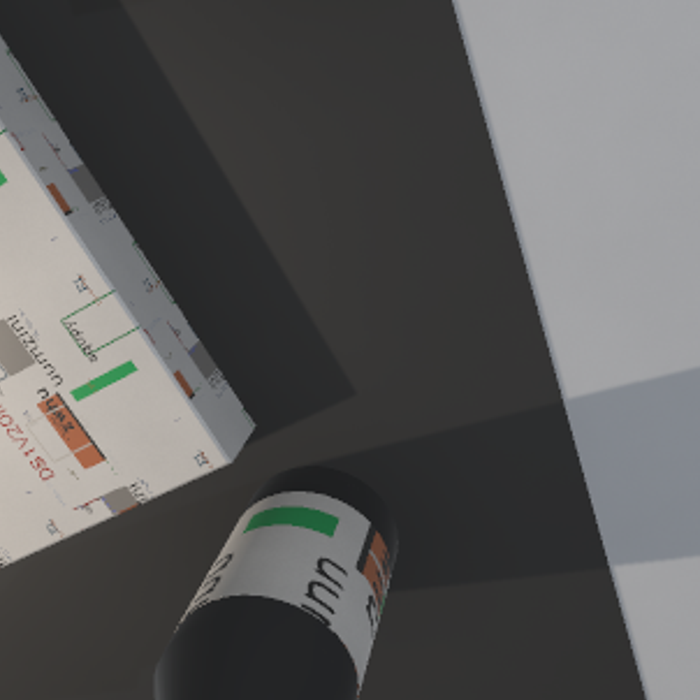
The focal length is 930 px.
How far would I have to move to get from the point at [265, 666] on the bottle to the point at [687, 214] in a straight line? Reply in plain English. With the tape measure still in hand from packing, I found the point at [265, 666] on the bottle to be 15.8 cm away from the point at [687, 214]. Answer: Measured in 3D, the distance from the point at [265, 666] on the bottle to the point at [687, 214] is 15.8 cm.
